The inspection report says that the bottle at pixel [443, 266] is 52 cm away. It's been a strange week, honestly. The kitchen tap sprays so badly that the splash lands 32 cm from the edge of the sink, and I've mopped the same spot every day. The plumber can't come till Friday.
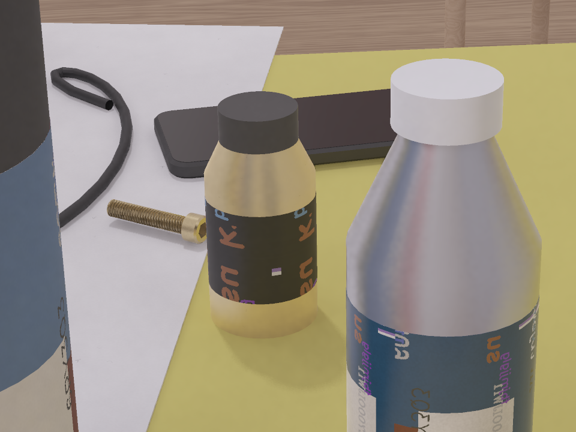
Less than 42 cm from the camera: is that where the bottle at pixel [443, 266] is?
no

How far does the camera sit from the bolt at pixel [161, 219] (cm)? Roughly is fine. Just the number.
84

